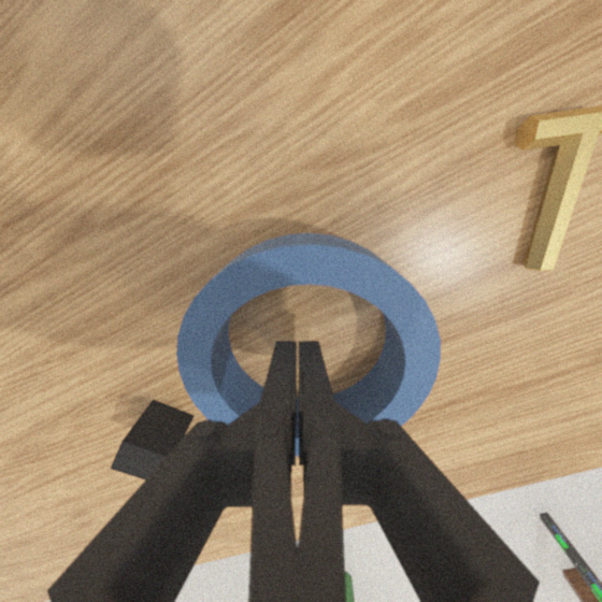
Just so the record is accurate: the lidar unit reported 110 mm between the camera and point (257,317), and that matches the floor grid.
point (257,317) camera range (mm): 110
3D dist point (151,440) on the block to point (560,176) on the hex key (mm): 200
